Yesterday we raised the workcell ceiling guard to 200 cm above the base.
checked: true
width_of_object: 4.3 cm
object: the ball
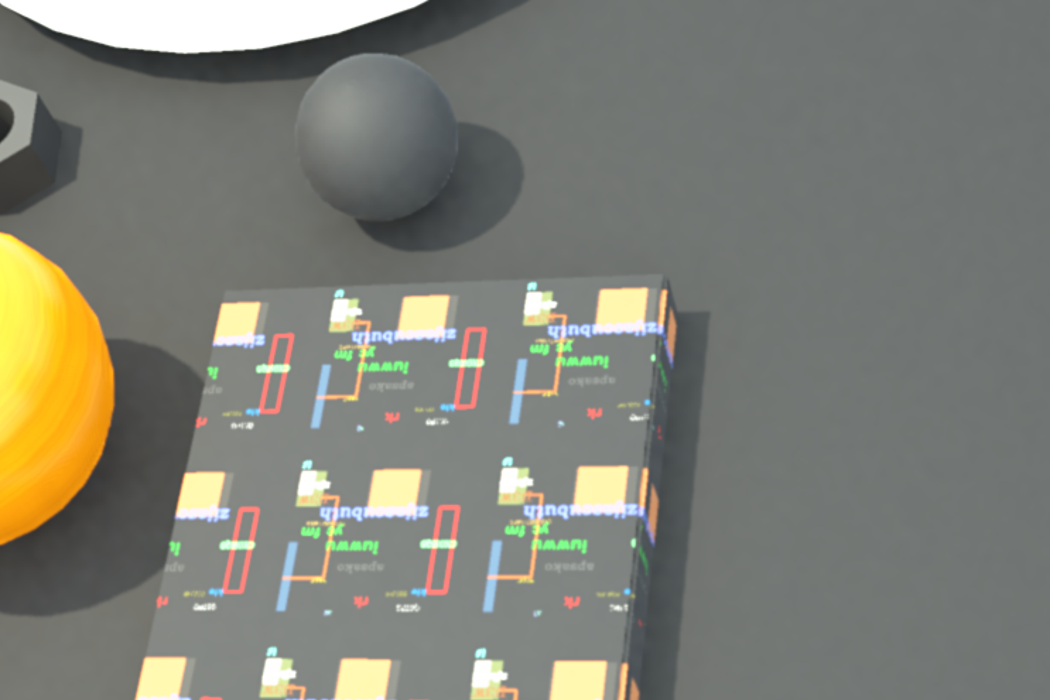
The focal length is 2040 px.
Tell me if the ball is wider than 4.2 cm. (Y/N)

Y.

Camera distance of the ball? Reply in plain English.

It's 53.6 cm away.

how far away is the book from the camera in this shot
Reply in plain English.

The camera is 49.3 cm from the book.

